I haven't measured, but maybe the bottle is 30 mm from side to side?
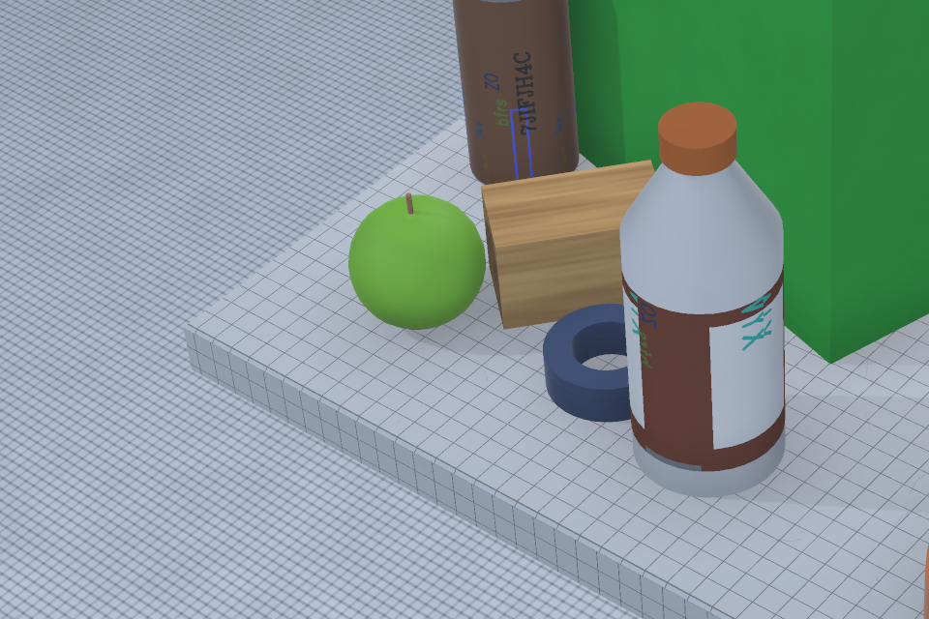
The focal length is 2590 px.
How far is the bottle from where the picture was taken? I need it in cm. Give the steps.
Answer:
Actual span: about 6.3 cm
Edge pixels: (623, 302), (783, 297)
Span in the image = sqrt((783 - 623)^2 + (302 - 297)^2) = 160 px
Distance = focal length * actual span / span in the image = 2590 * 6.3 / 160 = 102.0 cm
